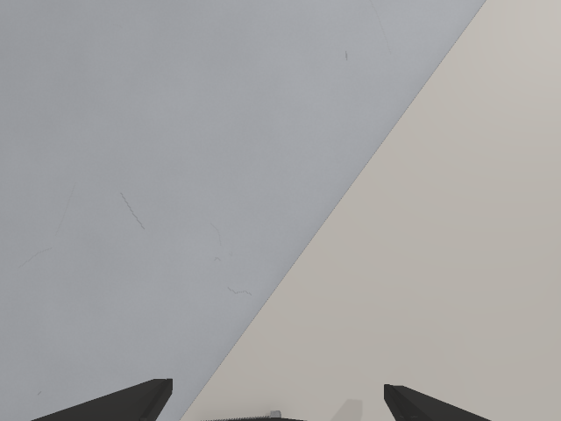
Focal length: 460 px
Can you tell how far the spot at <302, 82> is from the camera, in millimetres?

178 mm.

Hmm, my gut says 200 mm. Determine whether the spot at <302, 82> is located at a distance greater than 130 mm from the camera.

Yes.

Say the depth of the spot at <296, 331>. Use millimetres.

174 mm.

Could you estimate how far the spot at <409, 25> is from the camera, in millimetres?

177 mm.

